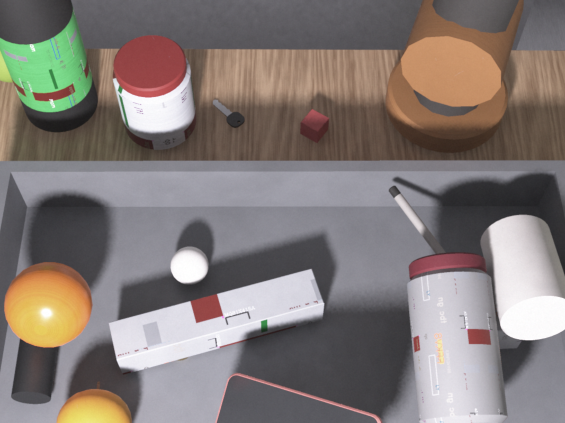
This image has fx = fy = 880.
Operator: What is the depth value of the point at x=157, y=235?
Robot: 38 in
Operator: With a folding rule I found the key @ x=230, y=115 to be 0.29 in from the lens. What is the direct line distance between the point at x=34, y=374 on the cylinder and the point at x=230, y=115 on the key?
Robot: 15.1 in
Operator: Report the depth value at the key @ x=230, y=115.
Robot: That 0.29 in doesn't fit this picture. I'd estimate 41.3 in.
